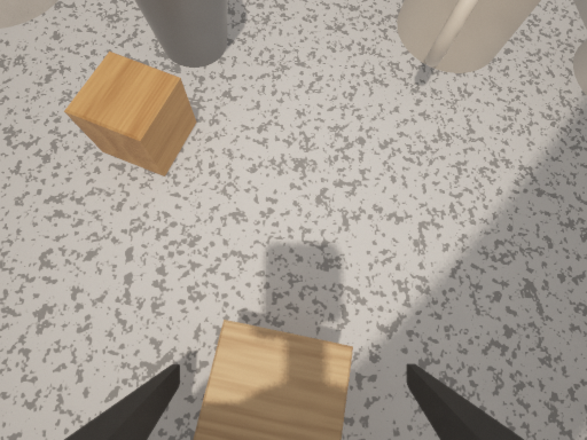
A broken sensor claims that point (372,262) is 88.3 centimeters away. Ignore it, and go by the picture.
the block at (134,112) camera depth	17.7 centimeters
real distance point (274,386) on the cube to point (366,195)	13.4 centimeters
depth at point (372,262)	20.5 centimeters
